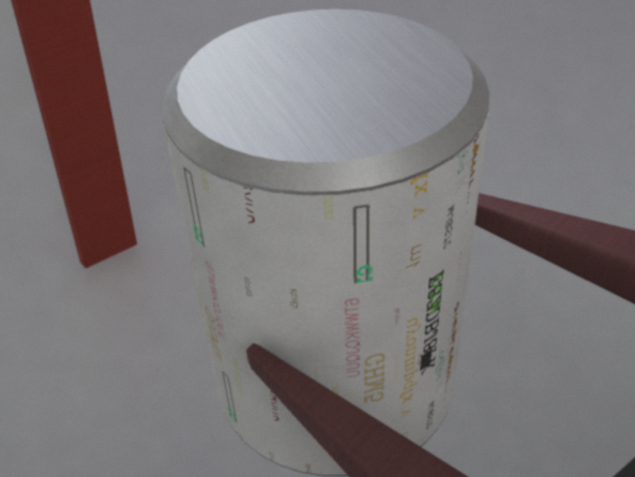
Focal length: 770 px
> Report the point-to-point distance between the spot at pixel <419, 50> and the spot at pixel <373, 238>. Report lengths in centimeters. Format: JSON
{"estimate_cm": 5}
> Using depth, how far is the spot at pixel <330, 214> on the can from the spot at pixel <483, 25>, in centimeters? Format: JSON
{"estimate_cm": 316}
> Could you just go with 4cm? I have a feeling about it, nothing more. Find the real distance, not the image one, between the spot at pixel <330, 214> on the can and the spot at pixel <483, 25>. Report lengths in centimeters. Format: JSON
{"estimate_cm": 316}
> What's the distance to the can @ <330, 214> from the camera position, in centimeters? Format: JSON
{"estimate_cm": 15}
